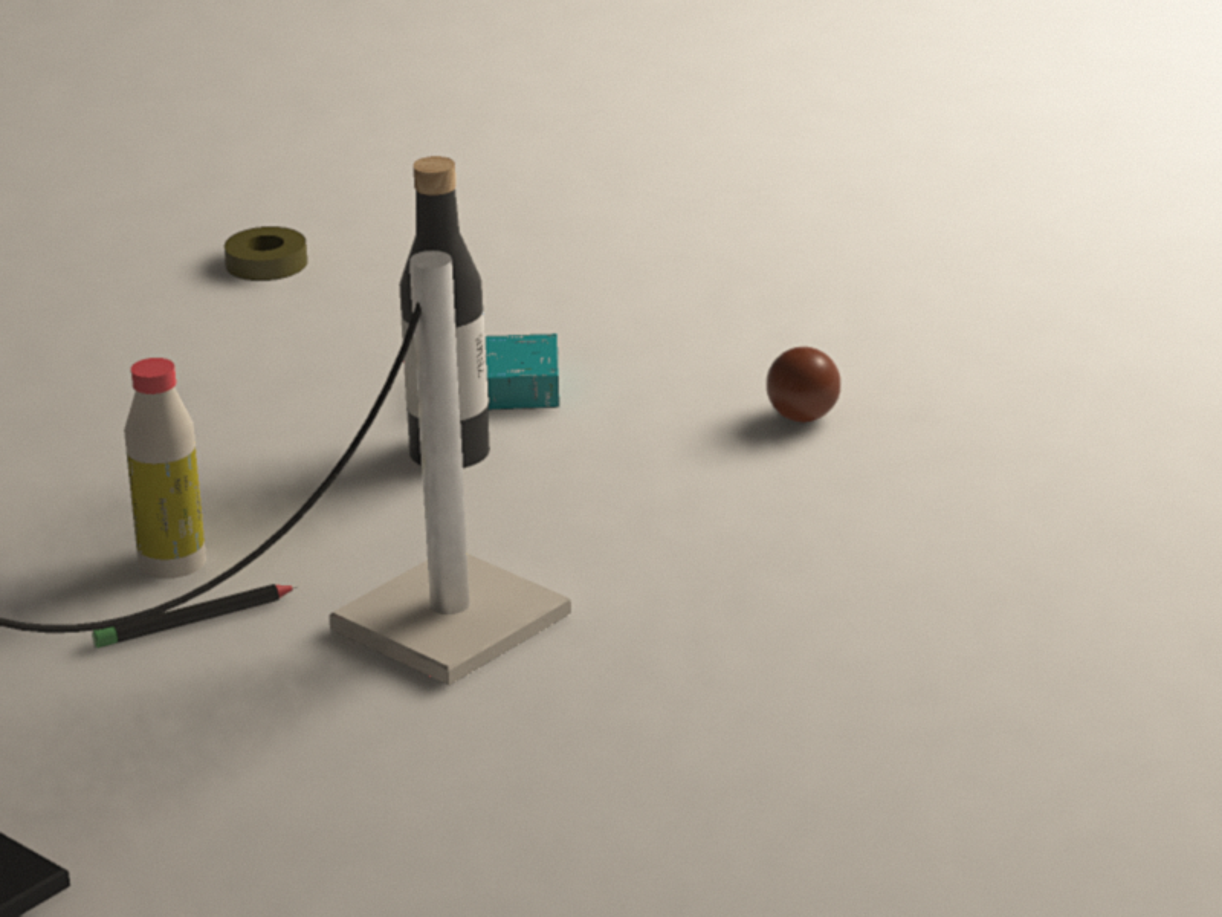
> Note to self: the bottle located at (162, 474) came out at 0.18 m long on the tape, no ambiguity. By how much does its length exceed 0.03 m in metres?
0.15 m.
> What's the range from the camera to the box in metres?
2.92 m.
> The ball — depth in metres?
2.85 m.
